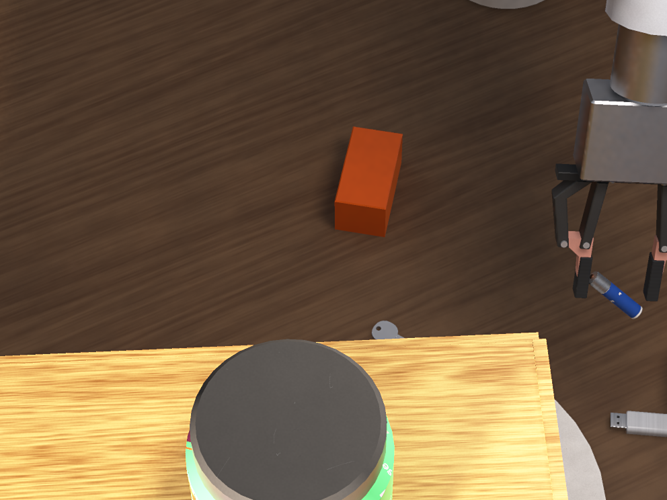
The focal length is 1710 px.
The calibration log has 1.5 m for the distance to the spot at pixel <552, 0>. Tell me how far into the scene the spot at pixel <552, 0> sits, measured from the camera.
That's given as 1.5 m.

